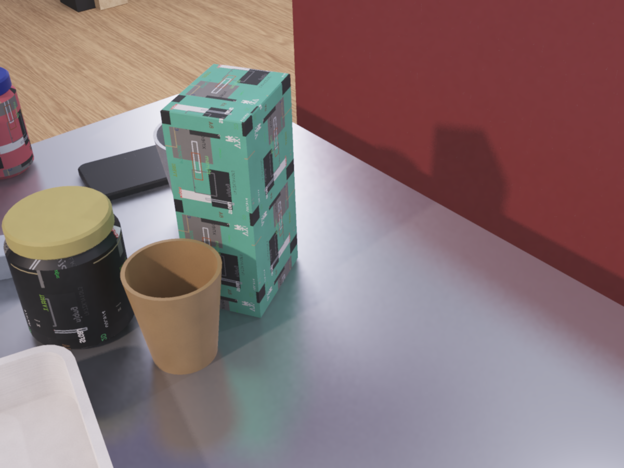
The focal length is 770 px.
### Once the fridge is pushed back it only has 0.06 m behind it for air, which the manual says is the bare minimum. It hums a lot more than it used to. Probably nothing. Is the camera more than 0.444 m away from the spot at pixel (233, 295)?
Yep

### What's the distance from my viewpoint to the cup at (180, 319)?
It's 0.517 m away.

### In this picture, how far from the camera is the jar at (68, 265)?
Maybe 0.532 m.

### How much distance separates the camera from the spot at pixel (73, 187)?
0.579 m, roughly.

